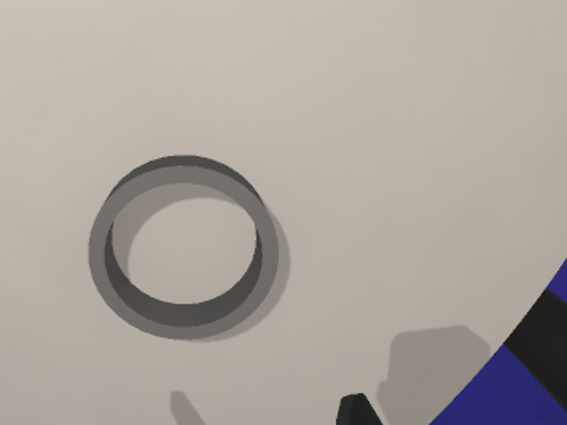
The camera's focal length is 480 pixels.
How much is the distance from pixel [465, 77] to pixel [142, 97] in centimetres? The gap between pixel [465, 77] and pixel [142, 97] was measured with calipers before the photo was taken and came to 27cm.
27
